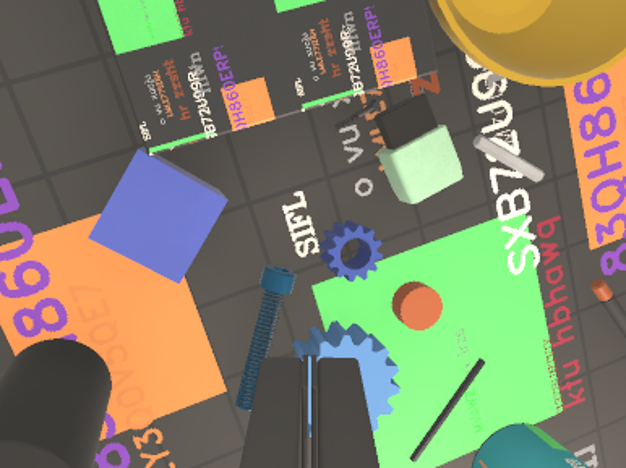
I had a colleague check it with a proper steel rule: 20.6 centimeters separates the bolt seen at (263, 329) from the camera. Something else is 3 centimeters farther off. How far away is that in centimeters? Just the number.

23.6

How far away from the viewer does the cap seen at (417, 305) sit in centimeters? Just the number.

22.2

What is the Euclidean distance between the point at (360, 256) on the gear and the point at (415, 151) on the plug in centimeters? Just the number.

4.7

